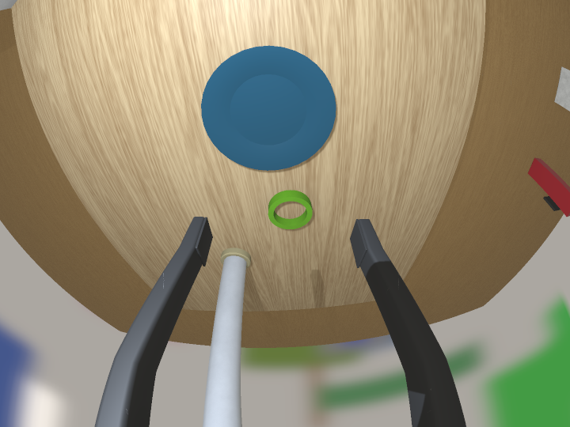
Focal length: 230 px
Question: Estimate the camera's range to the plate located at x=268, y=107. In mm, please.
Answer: approximately 370 mm

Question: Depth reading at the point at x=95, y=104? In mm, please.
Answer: approximately 325 mm

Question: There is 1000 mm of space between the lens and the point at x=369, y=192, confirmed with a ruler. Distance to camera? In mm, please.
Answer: 1000 mm

